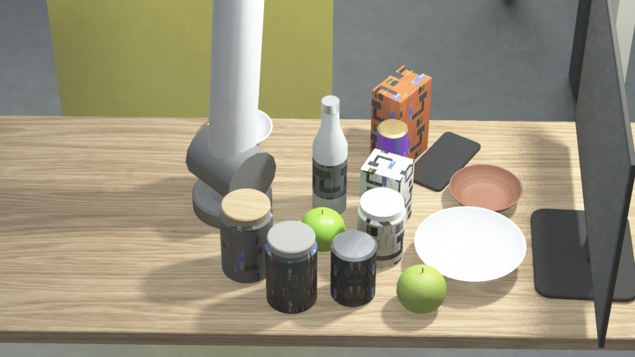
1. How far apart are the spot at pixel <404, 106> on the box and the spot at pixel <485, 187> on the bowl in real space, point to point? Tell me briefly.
Close to 0.21 m.
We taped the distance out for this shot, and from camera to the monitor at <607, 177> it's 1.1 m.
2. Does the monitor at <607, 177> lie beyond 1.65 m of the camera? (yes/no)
No
